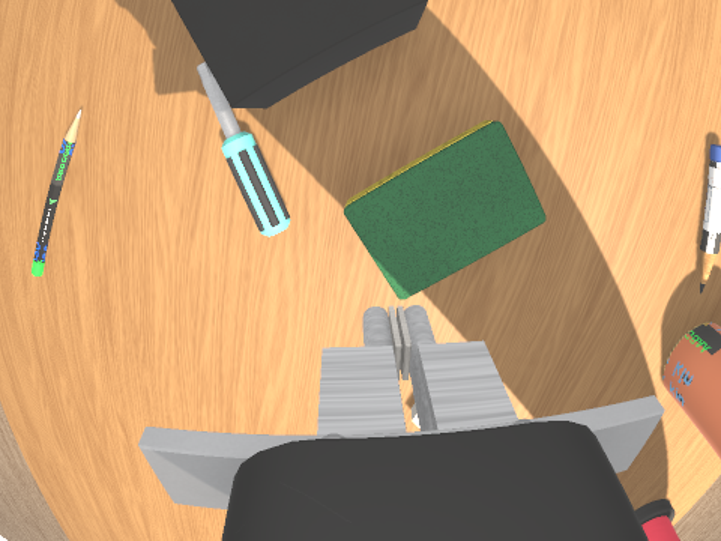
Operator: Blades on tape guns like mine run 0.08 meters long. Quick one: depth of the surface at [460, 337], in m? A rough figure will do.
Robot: about 0.26 meters
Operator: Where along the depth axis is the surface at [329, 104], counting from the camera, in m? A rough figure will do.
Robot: about 0.21 meters
